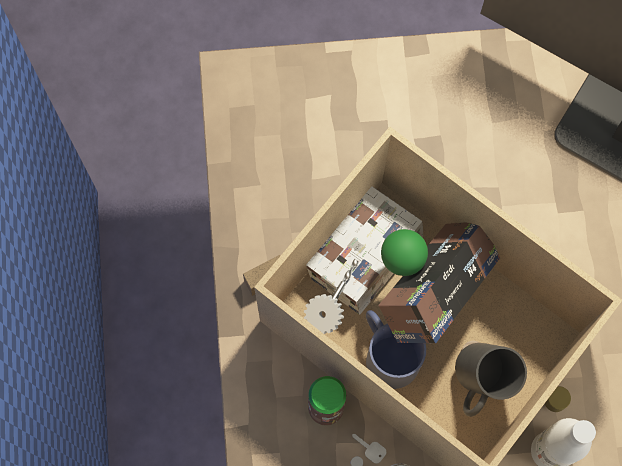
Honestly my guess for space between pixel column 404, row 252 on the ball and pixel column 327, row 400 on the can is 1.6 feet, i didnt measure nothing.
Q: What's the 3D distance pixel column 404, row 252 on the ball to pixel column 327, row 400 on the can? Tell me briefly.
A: Somewhere around 0.8 feet.
